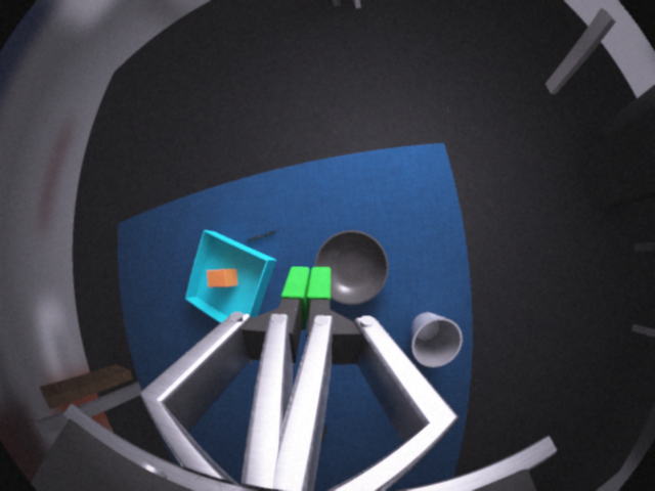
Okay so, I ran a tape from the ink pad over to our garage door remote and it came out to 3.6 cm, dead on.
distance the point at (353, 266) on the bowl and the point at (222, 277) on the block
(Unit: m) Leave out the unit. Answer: 0.254
